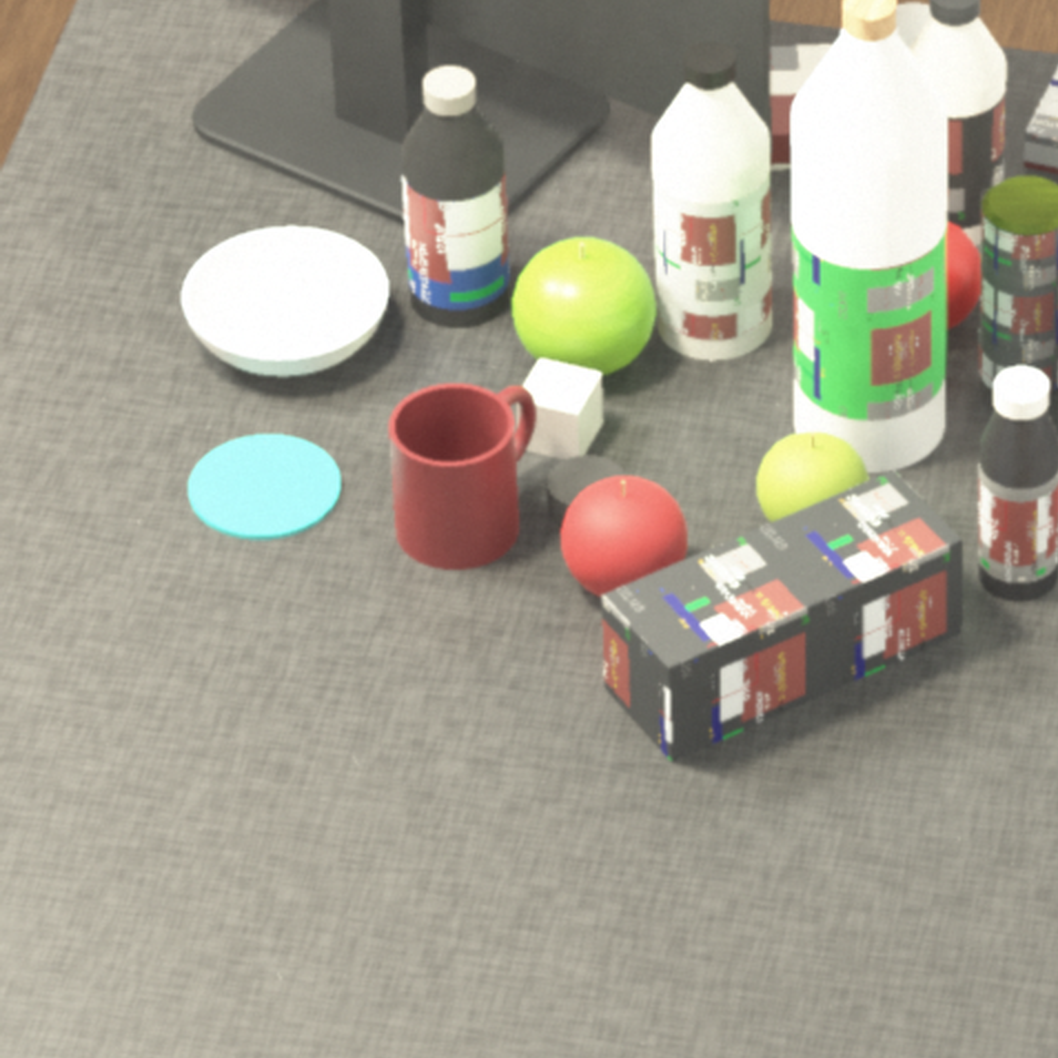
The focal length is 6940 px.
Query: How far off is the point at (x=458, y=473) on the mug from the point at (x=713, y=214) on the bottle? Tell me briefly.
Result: 0.24 meters or so.
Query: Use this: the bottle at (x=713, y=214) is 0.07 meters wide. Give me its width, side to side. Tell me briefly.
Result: The answer is 0.07 meters.
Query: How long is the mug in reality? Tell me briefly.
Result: 0.11 meters end to end.
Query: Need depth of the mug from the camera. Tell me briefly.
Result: That's 4.08 meters.
